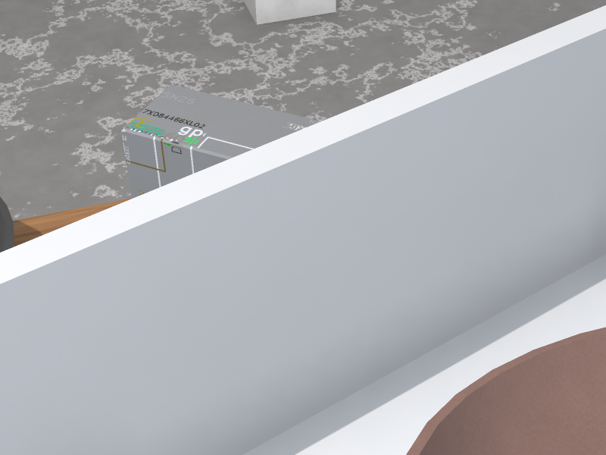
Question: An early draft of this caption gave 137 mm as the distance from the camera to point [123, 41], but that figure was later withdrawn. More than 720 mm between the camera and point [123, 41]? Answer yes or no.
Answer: Yes

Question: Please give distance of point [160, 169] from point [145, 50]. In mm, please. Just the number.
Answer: 1771

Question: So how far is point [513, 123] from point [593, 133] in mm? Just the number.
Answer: 49

